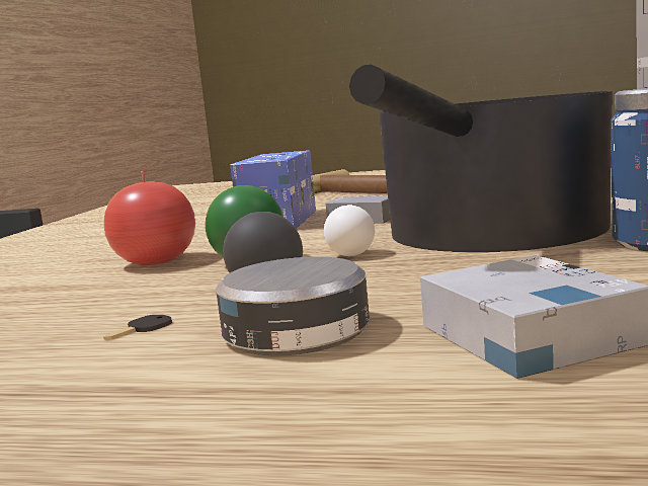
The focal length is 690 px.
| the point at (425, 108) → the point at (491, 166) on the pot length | 0.12 meters |
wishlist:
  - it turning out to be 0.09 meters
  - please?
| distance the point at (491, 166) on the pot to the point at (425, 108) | 0.12 meters |
